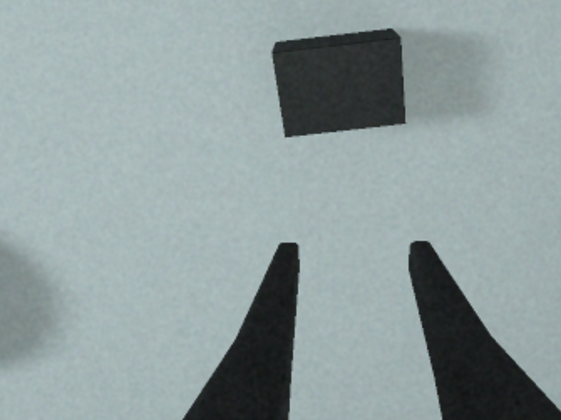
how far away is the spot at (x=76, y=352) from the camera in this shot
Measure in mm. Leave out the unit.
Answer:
394
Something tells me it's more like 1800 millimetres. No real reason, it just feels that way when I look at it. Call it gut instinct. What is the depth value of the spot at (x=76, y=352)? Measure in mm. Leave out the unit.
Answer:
394
